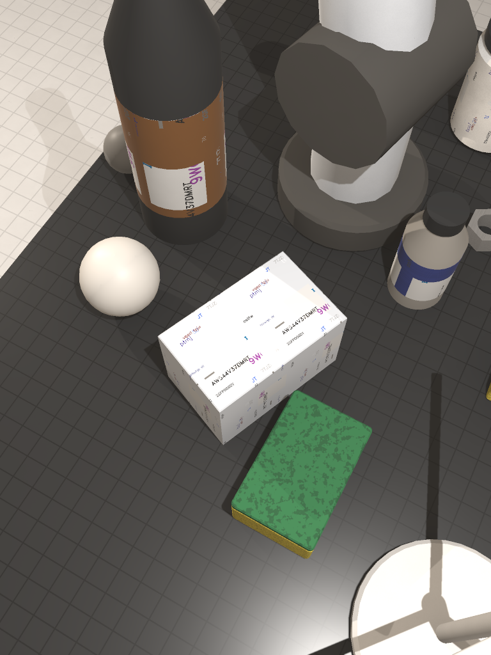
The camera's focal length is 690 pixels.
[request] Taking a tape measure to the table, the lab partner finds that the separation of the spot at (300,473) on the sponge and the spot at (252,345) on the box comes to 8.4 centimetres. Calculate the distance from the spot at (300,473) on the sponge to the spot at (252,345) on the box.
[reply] 8.4 centimetres
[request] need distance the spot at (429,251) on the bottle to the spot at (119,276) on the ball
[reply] about 20.8 centimetres
